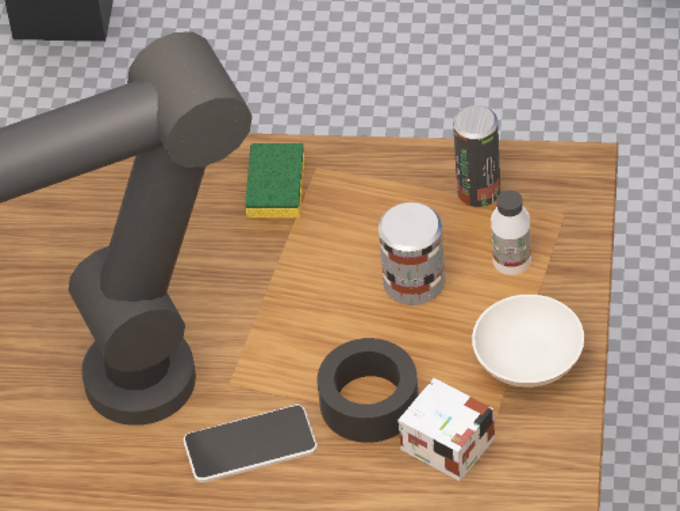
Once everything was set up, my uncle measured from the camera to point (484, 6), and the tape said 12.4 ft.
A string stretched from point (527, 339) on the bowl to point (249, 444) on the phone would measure 0.8 ft.
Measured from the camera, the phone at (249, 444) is 8.9 ft away.
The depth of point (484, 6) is 12.4 ft.
